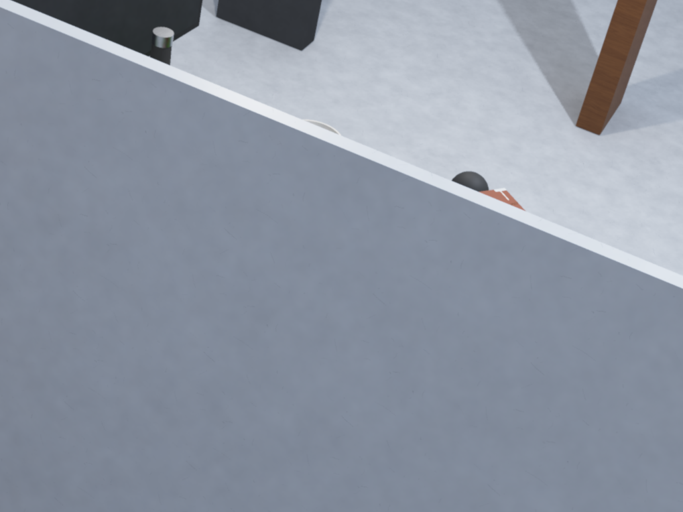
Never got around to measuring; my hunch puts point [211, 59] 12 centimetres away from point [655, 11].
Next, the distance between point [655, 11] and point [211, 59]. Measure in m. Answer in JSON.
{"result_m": 1.69}
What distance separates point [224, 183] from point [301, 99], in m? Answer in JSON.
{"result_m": 2.49}
